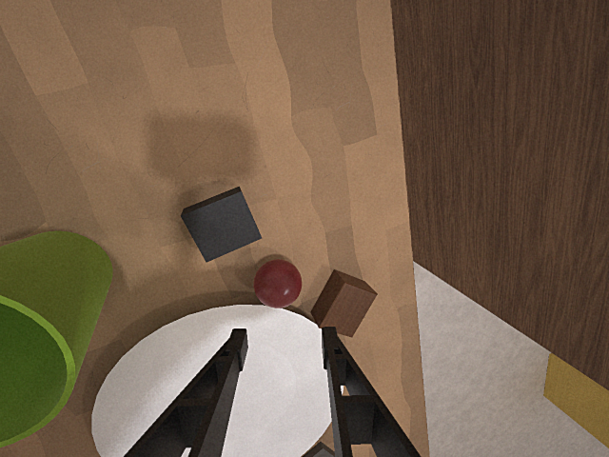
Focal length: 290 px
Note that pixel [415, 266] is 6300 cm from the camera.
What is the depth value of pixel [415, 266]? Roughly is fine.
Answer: It looks closer to 145 cm, so I'd double-check that 6300 cm.
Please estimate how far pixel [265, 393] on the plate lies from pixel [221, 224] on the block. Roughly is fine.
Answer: 18 cm.
